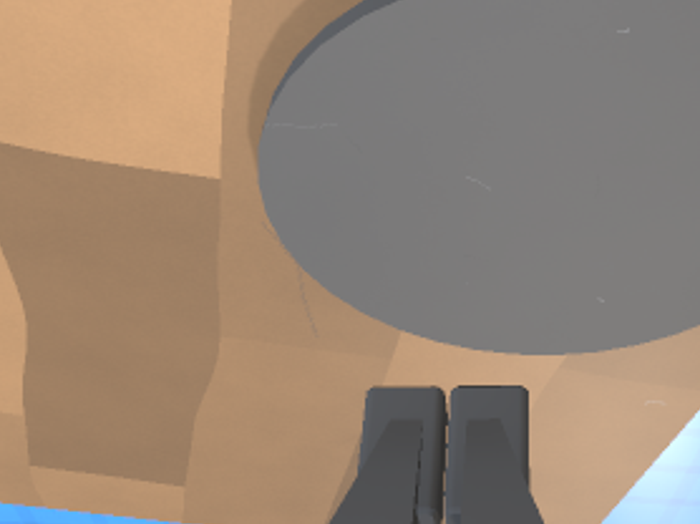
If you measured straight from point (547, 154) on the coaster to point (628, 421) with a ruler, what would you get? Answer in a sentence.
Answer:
I get 98 millimeters.
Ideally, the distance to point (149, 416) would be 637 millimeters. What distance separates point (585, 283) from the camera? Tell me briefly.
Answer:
Close to 181 millimeters.
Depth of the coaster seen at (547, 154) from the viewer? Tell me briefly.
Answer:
Around 155 millimeters.
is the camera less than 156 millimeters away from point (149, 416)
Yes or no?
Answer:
no
